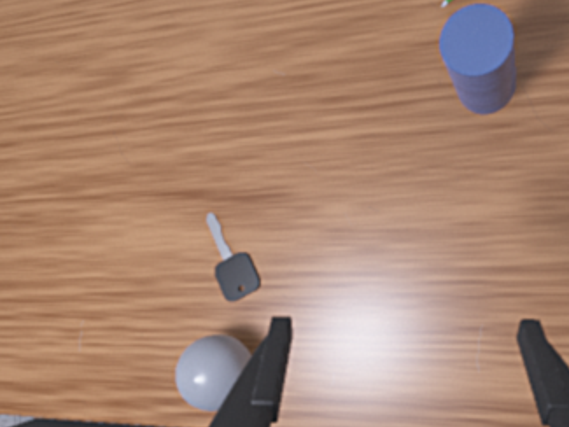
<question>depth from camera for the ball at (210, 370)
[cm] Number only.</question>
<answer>29</answer>
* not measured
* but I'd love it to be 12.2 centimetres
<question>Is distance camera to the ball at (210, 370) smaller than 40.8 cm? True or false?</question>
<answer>true</answer>
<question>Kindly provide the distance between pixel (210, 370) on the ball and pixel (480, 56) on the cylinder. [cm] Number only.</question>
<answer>20.7</answer>
